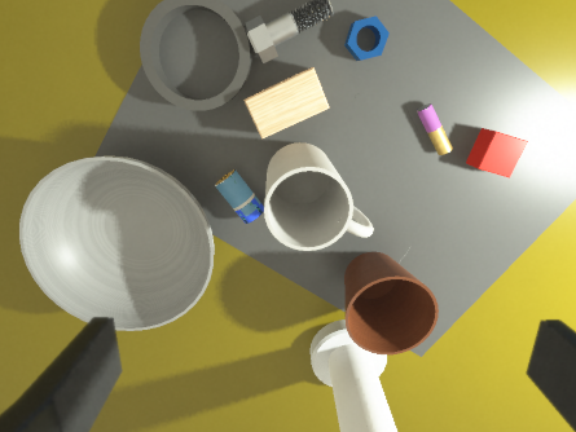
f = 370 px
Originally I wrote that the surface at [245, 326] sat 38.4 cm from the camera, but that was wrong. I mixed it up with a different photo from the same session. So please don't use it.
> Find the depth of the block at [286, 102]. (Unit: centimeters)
32 cm.
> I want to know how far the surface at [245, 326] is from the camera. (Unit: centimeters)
44.4 cm.
